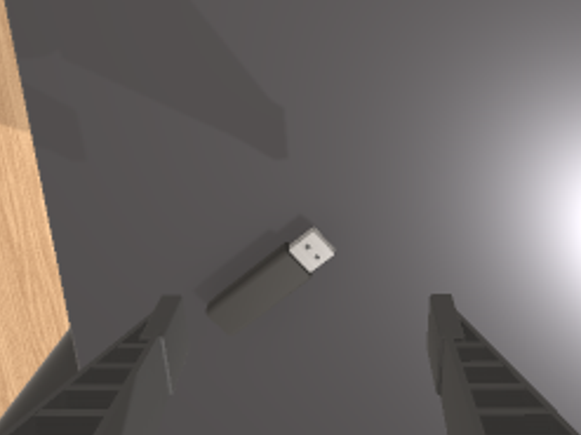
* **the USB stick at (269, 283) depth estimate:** 203 mm
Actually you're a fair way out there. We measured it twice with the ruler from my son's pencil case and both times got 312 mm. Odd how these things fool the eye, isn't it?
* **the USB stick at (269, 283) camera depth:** 312 mm
